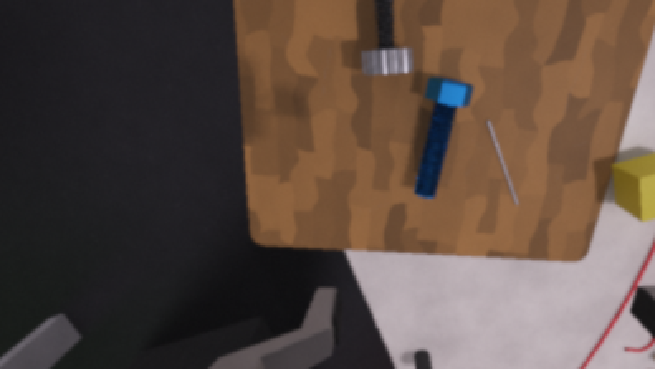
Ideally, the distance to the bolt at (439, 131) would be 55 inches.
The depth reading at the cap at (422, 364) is 15 inches.
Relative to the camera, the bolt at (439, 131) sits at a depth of 12 inches.
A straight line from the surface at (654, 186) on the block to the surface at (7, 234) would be 70 inches long.
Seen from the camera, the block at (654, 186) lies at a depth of 11 inches.
